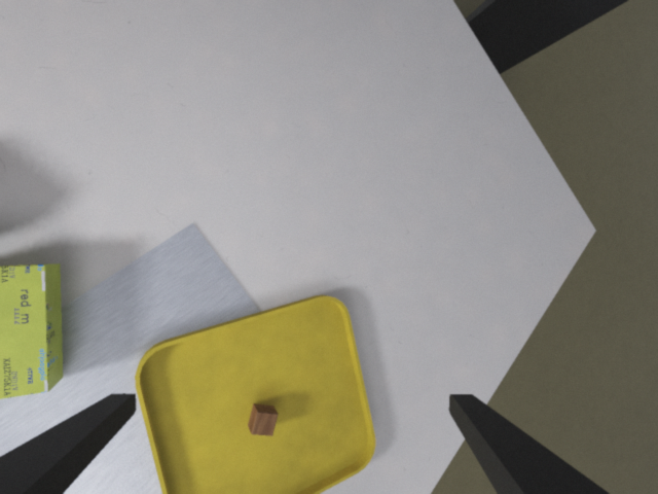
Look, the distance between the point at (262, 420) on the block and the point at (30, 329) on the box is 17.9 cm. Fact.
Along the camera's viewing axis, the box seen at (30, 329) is 22.8 cm out.
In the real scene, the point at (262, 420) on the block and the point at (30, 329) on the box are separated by 17.9 cm, point to point.
